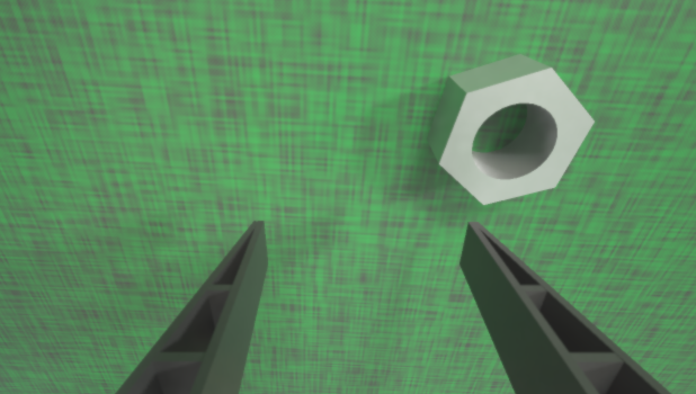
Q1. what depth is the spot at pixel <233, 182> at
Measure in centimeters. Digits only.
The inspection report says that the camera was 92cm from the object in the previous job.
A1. 13.8

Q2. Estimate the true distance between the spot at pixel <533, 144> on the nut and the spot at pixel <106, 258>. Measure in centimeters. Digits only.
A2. 17.8

